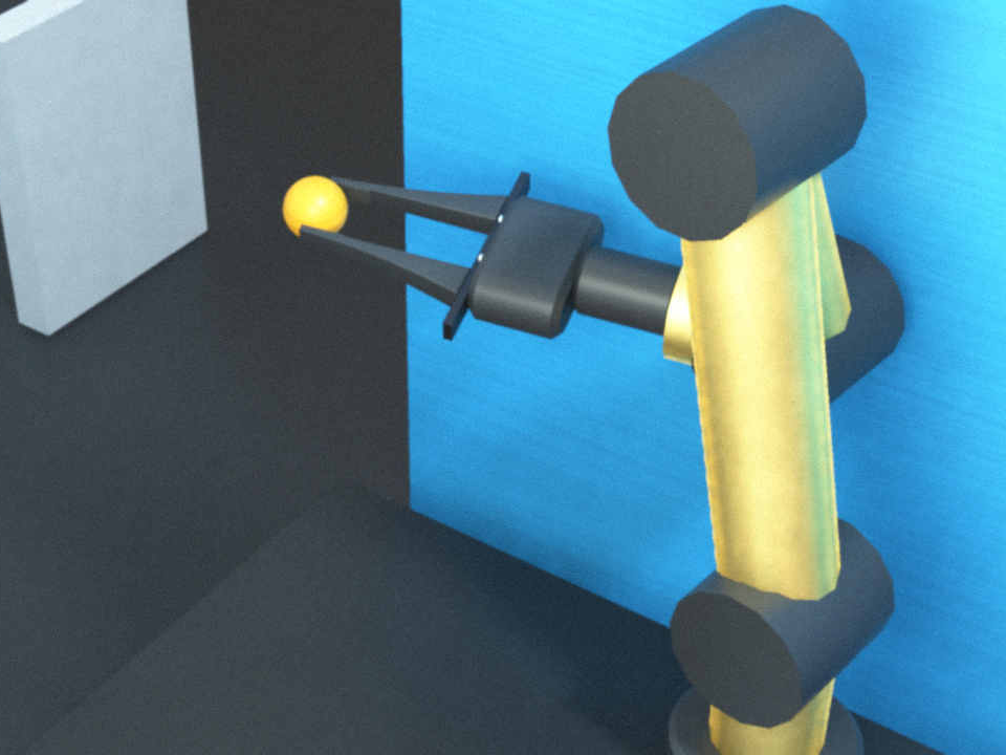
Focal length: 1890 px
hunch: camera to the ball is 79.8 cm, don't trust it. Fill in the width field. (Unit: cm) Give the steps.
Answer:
Distance from the camera ≈ 115.7 cm
Endpoints: (283, 208), (346, 201)
Apparent size = √((346 - 283)² + (208 - 201)²) = 63 px
Real size = distance from the camera · apparent size / focal length = 115.7 · 63 / 1890 = 3.9 cm
